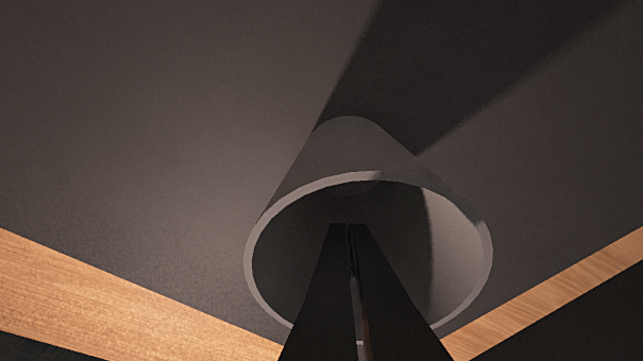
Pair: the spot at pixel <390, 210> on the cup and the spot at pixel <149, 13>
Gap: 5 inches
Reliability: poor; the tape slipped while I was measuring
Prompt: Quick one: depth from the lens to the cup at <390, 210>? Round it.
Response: About 6 inches

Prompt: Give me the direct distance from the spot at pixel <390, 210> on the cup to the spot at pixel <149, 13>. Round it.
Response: About 7 inches

